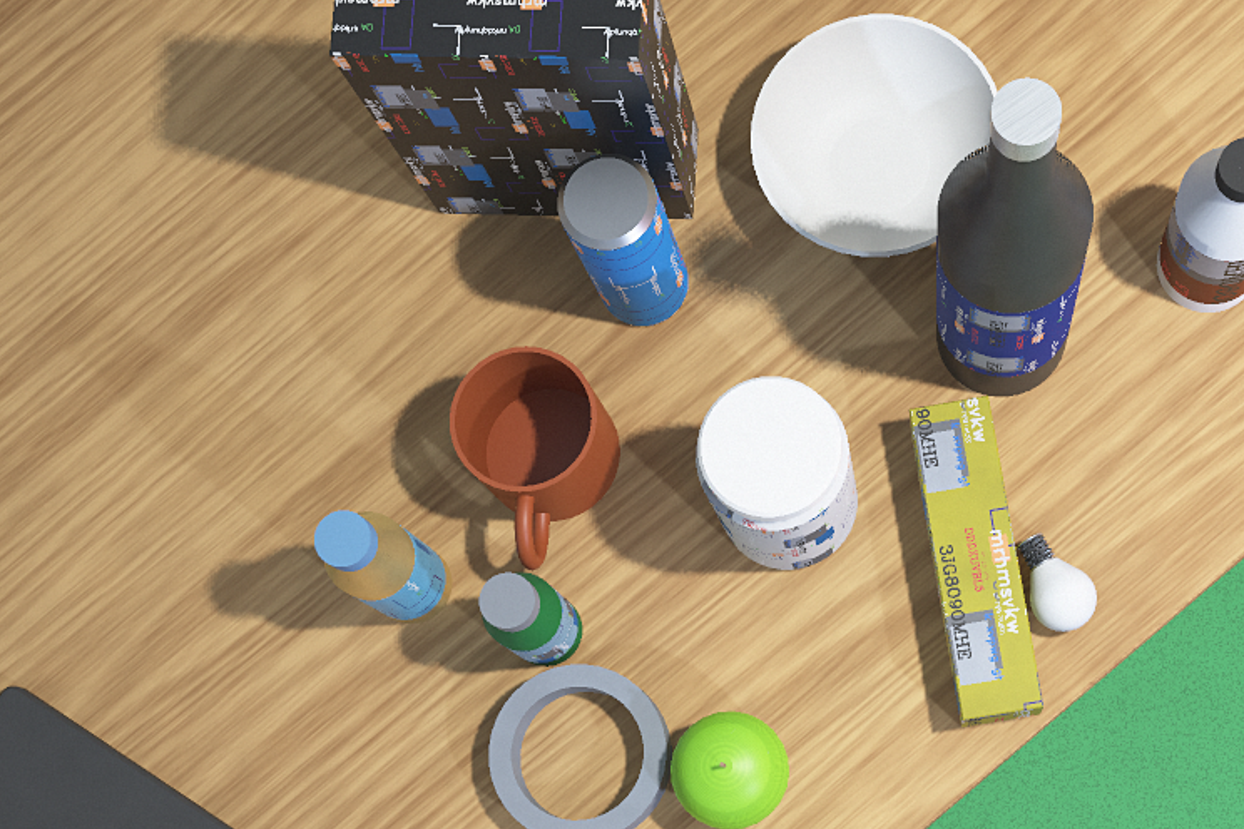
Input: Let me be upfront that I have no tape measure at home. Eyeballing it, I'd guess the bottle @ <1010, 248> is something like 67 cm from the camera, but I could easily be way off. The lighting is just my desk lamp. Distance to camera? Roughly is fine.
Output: Approximately 88 cm.
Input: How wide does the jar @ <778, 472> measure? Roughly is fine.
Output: Looks like 8 cm.
